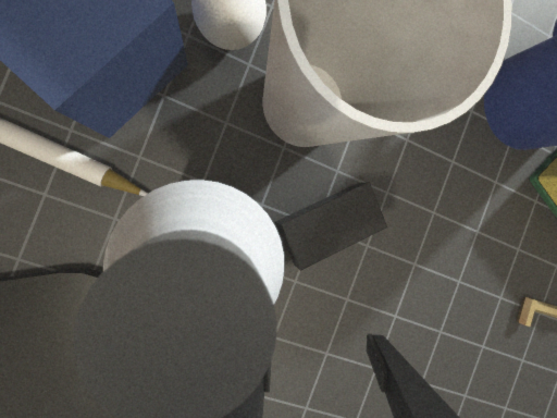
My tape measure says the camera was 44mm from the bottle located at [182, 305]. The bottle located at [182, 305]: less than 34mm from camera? Nope.
